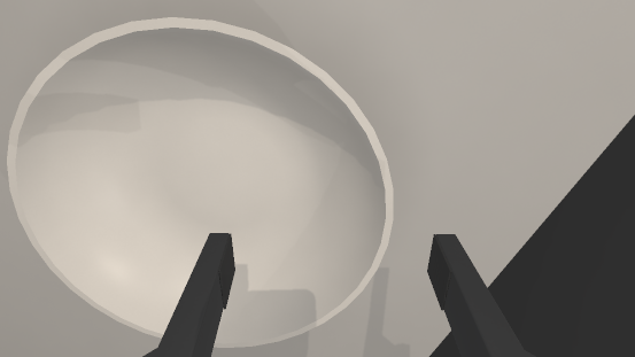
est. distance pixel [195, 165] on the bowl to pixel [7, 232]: 4.5 in
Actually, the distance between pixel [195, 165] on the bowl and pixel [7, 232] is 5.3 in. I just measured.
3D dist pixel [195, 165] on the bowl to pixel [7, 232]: 5.3 in
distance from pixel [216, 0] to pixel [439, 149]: 5.3 in
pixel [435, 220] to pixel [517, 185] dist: 1.9 in
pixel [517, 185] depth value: 8.9 in
